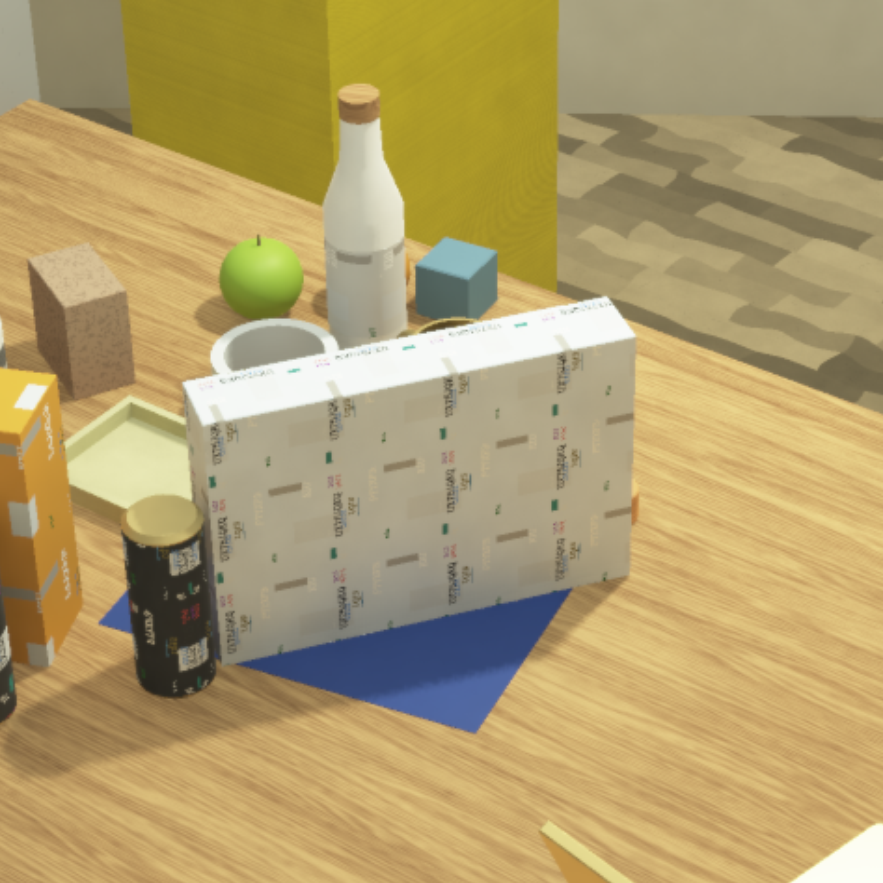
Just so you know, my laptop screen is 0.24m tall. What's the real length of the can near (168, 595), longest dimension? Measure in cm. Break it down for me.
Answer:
Depth ≈ 181.2 cm
Opposite edges: (160, 494), (176, 696)
Span in pixels = sqrt((176 - 160)^2 + (696 - 494)^2) = 203 px
Focal length ≈ 2800 px
Actual span = depth * span in pixels / focal length = 181.2 * 203 / 2800 = 13.1 cm
